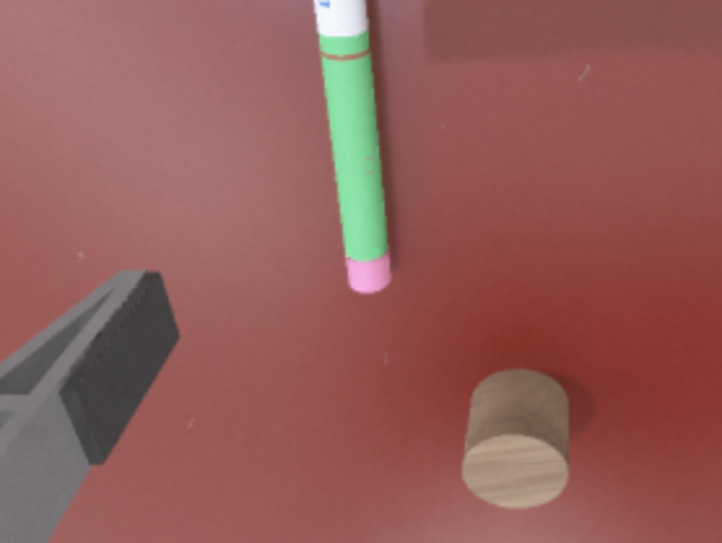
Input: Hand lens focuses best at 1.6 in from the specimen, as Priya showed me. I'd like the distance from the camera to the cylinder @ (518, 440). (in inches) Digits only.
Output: 10.1
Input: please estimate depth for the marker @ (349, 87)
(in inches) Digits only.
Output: 8.3
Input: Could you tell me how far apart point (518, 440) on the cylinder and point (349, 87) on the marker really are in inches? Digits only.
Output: 4.8
